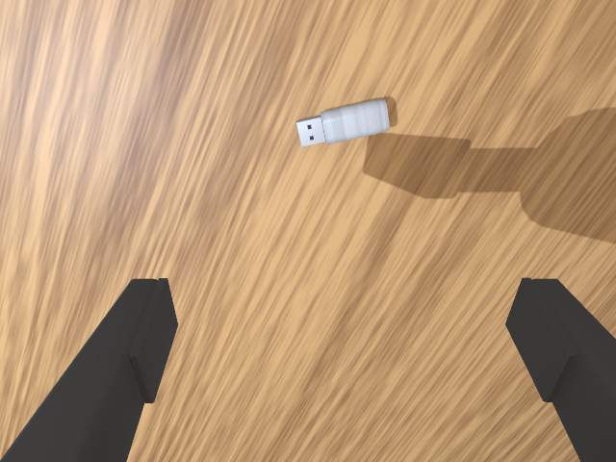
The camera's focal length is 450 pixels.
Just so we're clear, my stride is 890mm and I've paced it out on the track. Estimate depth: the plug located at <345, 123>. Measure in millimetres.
208mm.

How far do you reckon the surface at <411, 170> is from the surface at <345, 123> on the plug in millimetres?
45mm.

